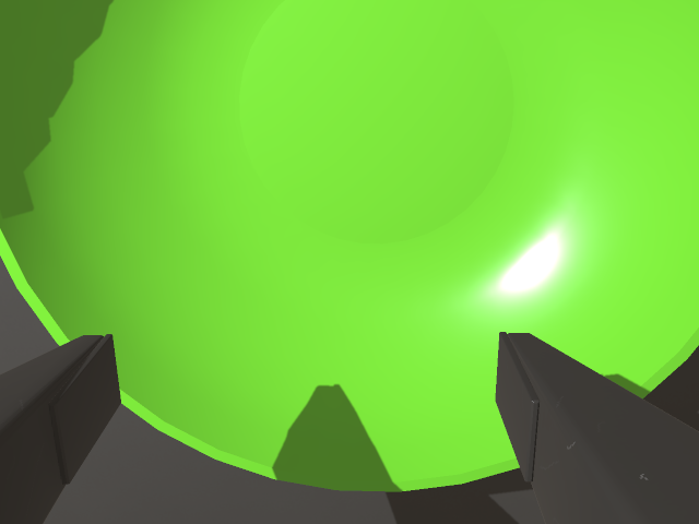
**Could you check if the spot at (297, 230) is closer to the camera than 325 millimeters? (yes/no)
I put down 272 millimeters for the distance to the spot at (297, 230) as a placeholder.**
yes

